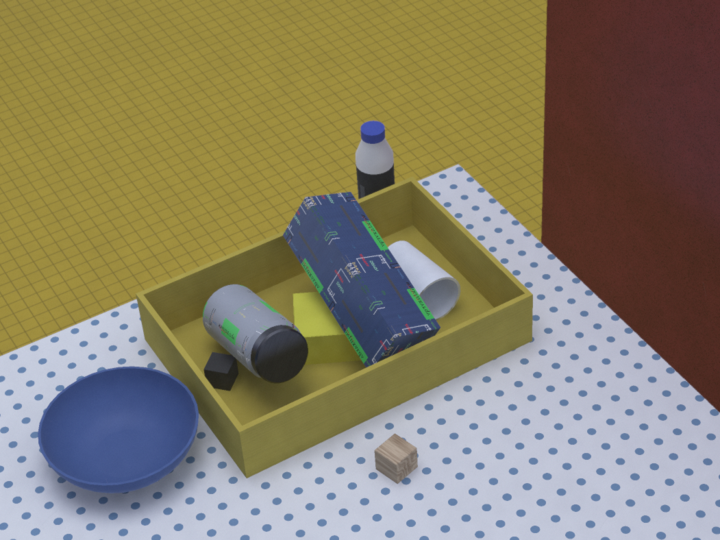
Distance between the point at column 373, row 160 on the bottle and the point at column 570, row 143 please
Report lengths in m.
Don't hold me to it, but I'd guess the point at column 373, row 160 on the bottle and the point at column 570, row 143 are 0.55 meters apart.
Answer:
0.31 meters.
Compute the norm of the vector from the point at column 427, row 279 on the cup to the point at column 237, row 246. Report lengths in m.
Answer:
1.21 meters.
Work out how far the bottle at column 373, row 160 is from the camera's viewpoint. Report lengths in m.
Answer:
2.05 meters.
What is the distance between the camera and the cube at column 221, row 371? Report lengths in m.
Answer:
1.89 meters.
